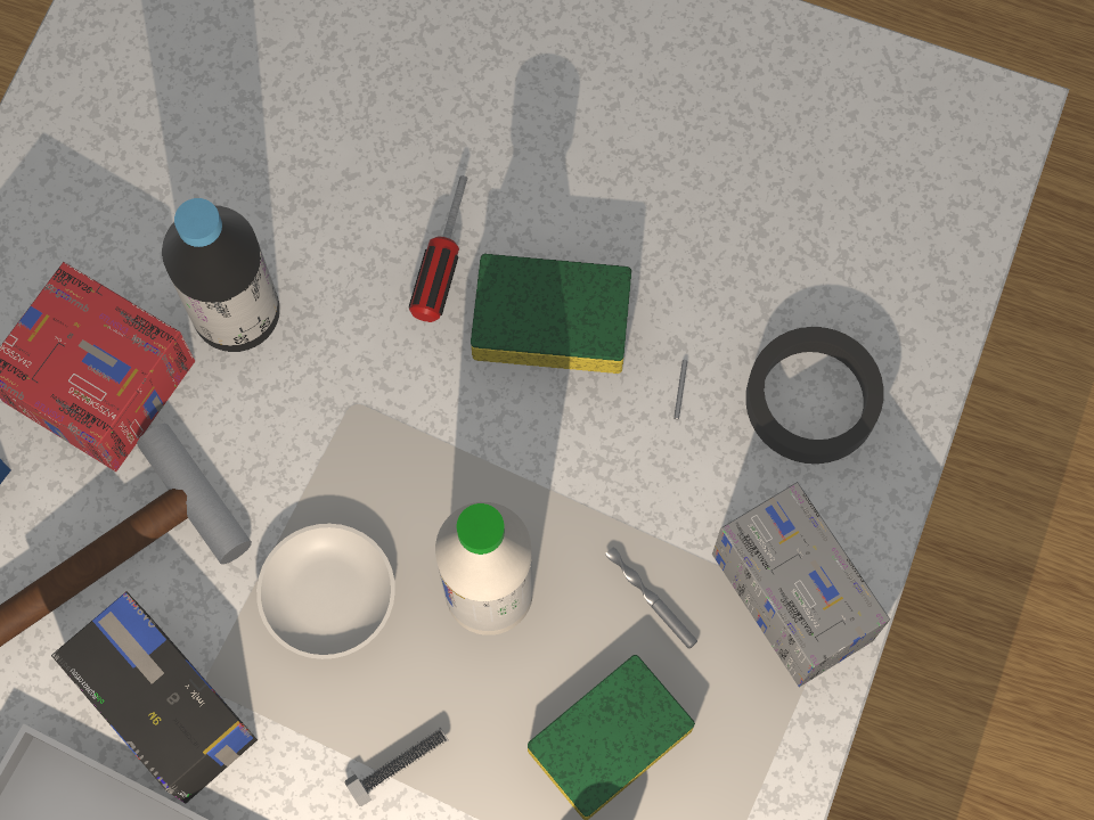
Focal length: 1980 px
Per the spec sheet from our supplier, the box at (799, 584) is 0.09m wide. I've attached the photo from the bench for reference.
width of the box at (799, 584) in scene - 0.09m
